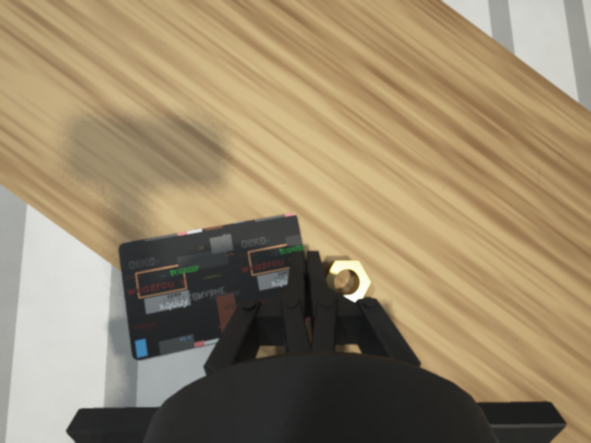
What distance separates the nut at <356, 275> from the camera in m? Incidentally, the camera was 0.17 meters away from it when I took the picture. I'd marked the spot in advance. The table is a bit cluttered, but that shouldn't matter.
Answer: 0.17
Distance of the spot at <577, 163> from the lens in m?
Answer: 0.21
